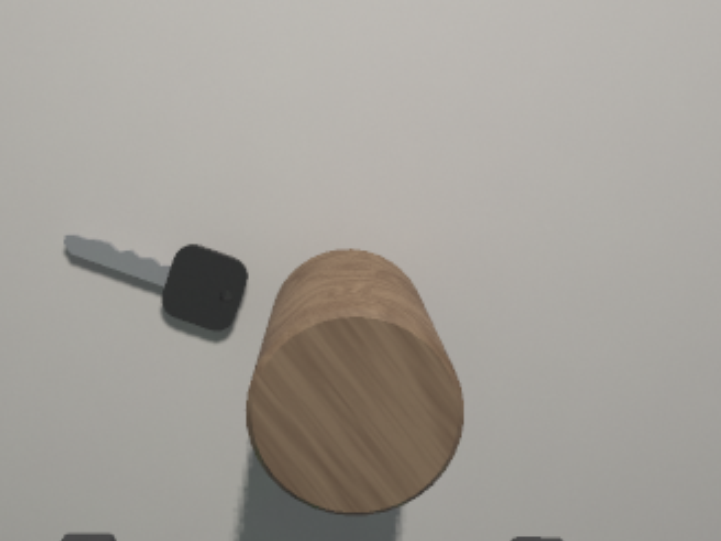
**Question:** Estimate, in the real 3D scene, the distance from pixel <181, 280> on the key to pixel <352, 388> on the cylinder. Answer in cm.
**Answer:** The direct distance between pixel <181, 280> on the key and pixel <352, 388> on the cylinder works out to 9.7 cm.

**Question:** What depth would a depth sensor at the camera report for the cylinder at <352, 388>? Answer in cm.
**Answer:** The camera sees the cylinder at <352, 388> at a depth of 19.2 cm.

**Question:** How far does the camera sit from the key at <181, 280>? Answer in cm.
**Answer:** Relative to the camera, the key at <181, 280> sits at a depth of 27 cm.

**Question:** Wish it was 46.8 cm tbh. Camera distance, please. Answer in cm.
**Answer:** The z-distance from the camera to the key at <181, 280> is 27 cm.

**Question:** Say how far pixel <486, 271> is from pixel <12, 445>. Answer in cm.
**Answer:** The direct distance between pixel <486, 271> and pixel <12, 445> works out to 16.3 cm.

